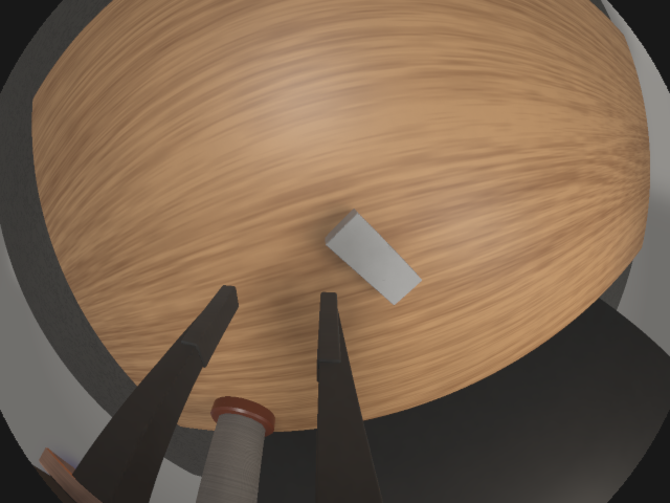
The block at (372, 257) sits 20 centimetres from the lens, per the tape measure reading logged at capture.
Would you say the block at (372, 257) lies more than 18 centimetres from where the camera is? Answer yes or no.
Yes

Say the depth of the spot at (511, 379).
Roughly 54 centimetres

